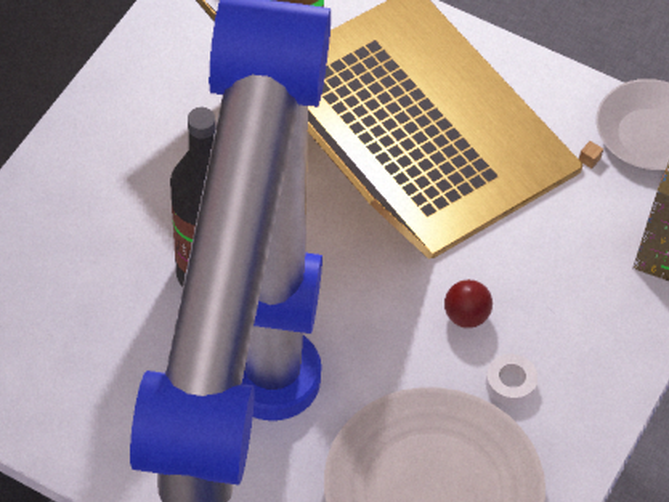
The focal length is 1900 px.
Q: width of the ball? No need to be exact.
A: 6 cm
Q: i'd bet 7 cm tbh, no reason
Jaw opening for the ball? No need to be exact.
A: 6 cm
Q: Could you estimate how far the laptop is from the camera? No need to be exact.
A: 241 cm
